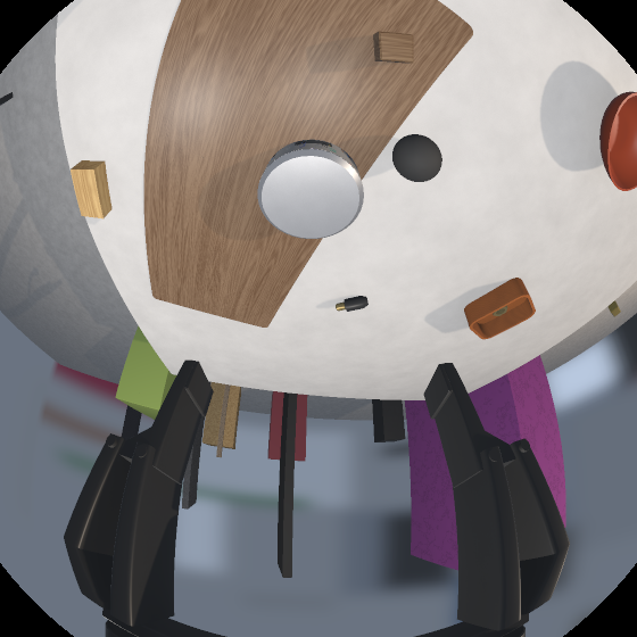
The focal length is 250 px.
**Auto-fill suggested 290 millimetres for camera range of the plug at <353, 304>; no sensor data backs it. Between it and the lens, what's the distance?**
330 millimetres

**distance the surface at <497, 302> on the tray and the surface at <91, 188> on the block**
528 millimetres

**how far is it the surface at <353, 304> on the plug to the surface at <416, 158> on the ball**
212 millimetres

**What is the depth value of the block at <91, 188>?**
154 millimetres

